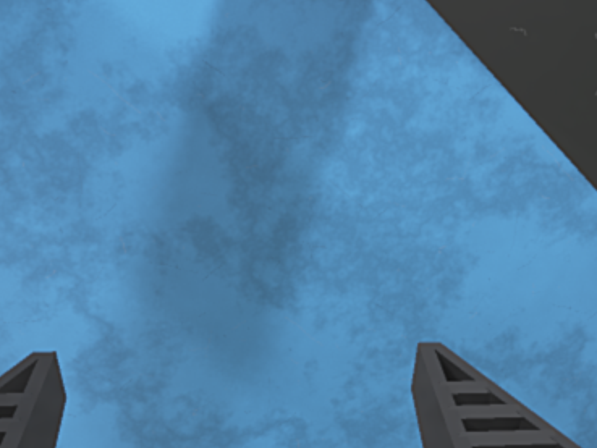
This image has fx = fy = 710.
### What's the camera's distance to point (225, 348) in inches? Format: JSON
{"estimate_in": 14.8}

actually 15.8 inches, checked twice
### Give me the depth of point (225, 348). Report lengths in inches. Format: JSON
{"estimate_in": 15.8}

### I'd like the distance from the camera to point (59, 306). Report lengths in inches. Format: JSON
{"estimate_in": 14.6}

